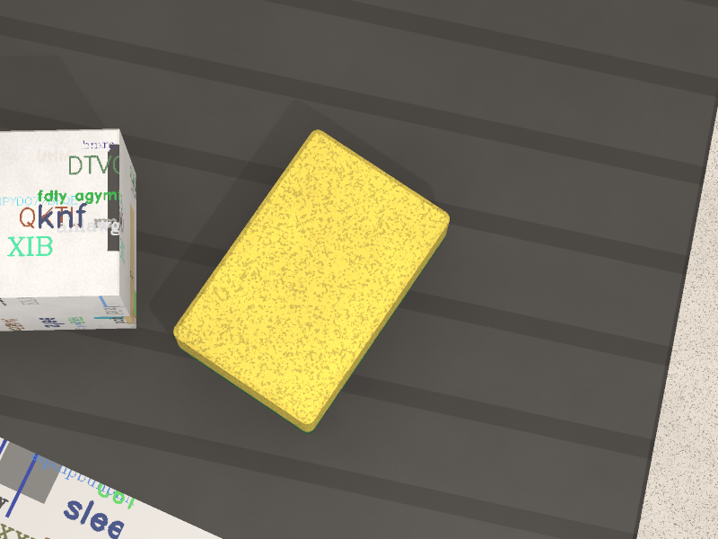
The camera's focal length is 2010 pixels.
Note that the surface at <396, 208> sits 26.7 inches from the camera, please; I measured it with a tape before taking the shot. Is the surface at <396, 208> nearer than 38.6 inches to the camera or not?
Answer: Yes.
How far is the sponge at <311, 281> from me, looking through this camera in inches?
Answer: 26.5 inches.
